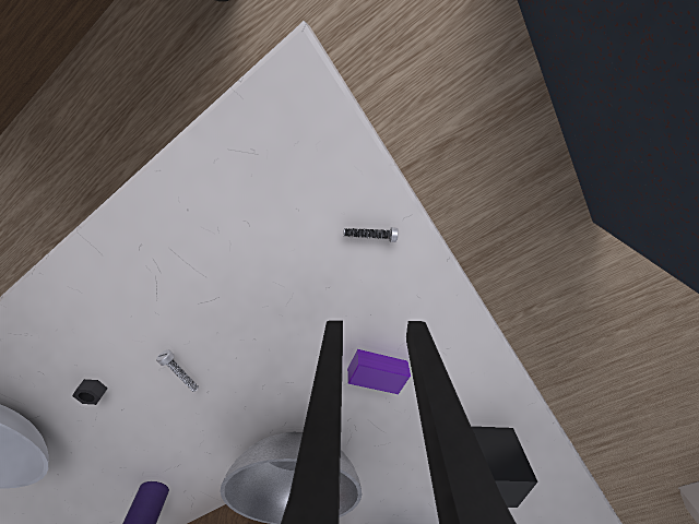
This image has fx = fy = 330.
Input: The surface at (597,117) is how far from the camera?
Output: 58.5 centimeters from the camera.
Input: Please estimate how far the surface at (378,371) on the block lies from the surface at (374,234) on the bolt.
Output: About 9.5 centimeters.
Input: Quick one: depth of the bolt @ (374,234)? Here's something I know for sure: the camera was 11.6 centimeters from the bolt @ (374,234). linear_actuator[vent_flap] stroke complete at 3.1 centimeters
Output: It's 11.6 centimeters away.
